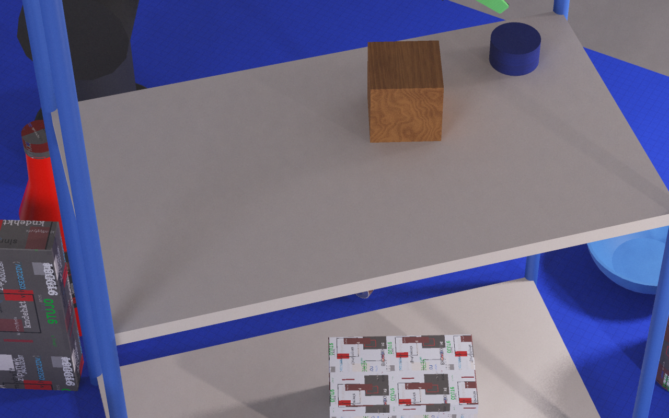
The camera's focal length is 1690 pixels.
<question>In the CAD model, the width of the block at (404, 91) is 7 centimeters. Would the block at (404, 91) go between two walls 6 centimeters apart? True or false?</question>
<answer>False.</answer>
